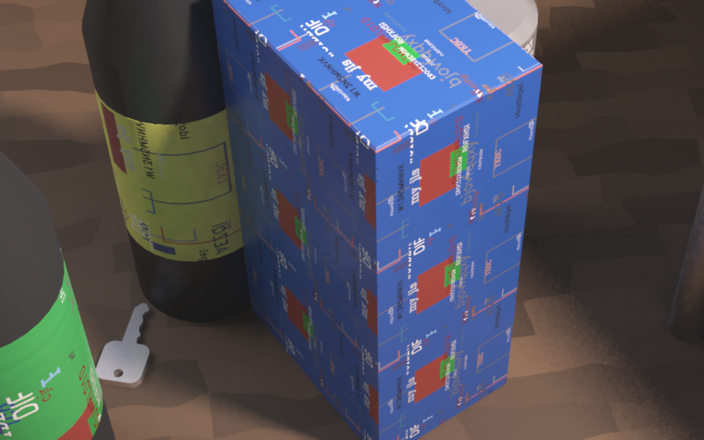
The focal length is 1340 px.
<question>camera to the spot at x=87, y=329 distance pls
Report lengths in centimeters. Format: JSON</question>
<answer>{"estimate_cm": 55.4}</answer>
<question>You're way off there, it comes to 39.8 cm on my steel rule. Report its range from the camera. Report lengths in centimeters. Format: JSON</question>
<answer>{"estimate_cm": 39.8}</answer>
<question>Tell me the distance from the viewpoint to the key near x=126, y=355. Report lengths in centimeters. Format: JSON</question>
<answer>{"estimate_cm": 38.8}</answer>
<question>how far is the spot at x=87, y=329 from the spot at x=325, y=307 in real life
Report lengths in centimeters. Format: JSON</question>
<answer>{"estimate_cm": 9.1}</answer>
